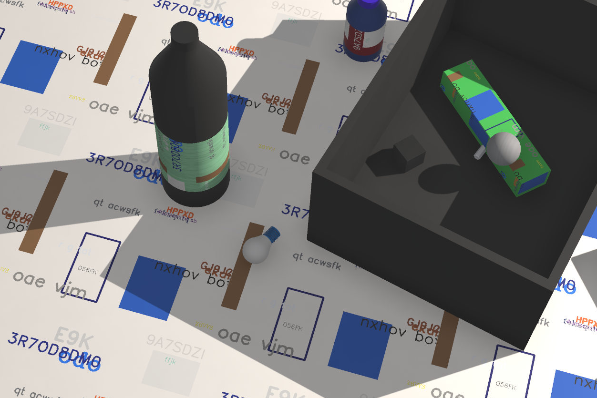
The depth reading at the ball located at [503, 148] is 1.5 metres.
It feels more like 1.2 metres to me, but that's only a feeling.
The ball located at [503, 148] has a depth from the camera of 1.5 metres.
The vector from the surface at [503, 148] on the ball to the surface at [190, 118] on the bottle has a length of 0.4 metres.
